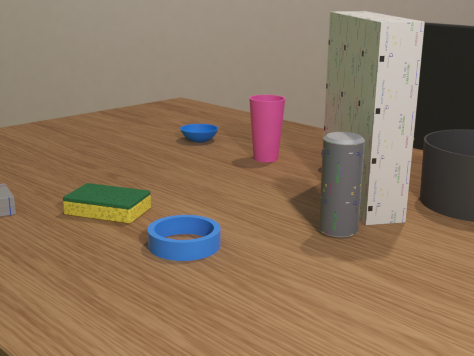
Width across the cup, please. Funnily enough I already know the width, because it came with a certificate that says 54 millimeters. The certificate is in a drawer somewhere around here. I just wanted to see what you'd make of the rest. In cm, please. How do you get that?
Real size = 5.4 cm (from the question)
No estimate is needed, so the answer is 5.4 cm.
